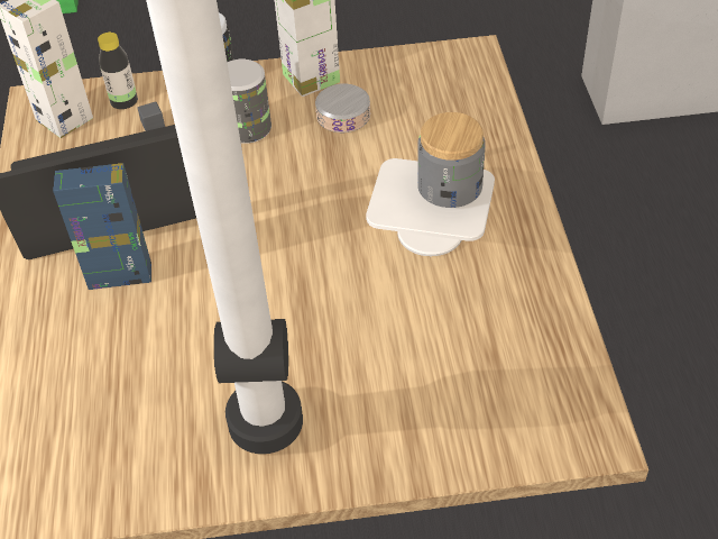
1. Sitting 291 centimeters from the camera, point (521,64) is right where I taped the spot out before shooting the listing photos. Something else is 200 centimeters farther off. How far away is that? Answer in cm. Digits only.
491
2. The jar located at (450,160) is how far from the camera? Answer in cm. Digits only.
134
